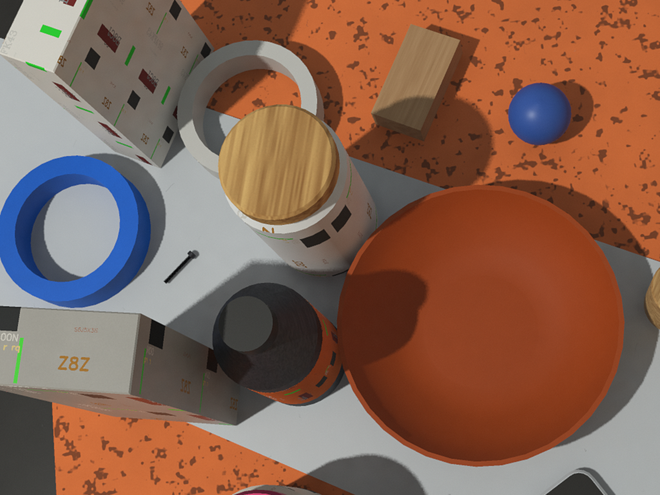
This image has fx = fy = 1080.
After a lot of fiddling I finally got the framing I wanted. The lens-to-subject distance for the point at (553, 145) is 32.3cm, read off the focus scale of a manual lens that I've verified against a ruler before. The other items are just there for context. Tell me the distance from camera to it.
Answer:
32.3cm.
